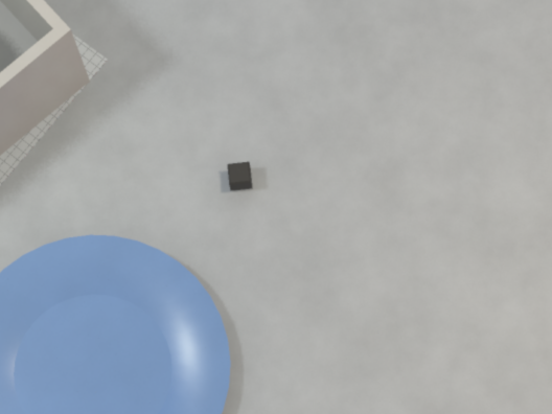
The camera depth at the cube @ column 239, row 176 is 1.9 meters.
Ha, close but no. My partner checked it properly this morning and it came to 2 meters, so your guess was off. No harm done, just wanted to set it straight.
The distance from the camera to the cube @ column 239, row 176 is 2 meters.
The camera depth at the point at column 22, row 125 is 2 meters.
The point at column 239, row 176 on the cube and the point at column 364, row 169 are 0.1 meters apart.
